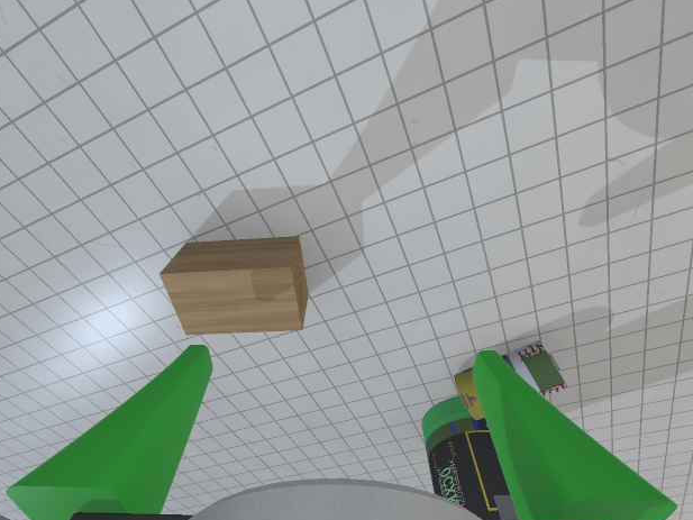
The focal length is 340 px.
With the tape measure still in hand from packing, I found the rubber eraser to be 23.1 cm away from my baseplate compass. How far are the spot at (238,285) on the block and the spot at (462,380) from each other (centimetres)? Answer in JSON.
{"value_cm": 13.3}
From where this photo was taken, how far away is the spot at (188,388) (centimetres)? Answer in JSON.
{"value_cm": 11.4}
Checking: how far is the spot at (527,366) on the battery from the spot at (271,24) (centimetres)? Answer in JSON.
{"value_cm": 18.9}
